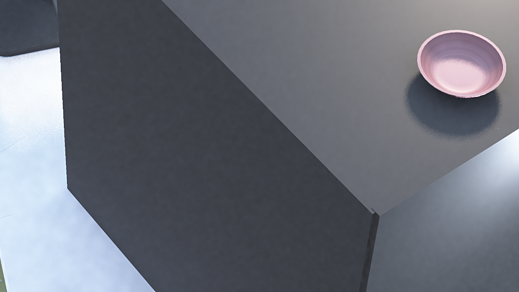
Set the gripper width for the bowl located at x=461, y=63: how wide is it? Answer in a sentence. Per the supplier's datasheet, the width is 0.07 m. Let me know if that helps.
No need to estimate: it's 0.07 m.

